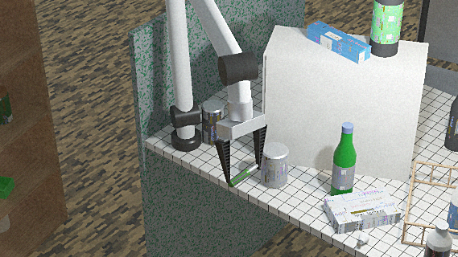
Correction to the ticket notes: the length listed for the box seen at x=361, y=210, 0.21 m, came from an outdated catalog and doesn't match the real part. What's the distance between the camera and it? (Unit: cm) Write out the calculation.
True size ≈ 18.0 cm
Edge pixels: (328, 216), (395, 203)
Size in the image = √((395 − 328)² + (216 − 203)²) = 68 px
Focal length ≈ 880 px
Distance = focal length × true size ÷ size in the image = 880 × 18.0 ÷ 68 = 232.9 cm
